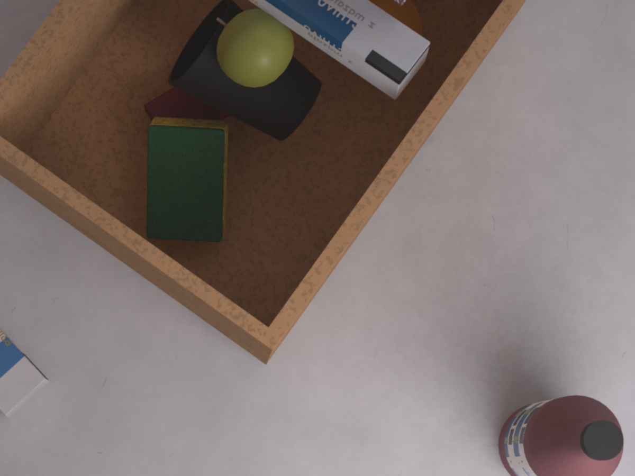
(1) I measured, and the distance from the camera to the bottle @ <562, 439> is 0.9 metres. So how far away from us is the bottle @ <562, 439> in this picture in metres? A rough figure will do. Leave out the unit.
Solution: 0.9
